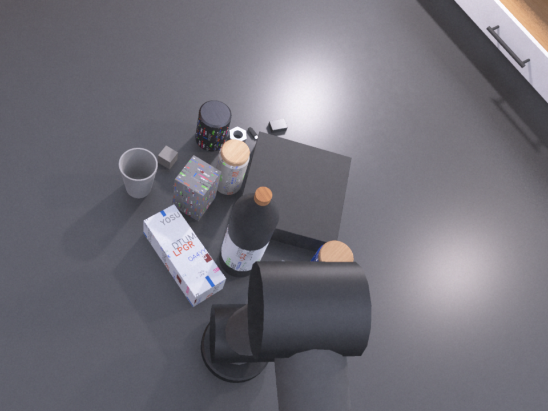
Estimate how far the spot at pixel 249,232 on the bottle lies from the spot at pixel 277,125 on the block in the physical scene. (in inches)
18.1
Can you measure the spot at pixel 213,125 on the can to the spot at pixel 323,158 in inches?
10.7
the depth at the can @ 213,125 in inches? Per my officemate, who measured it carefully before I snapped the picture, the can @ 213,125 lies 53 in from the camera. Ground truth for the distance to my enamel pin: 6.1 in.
53
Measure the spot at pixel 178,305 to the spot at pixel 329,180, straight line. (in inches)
17.3
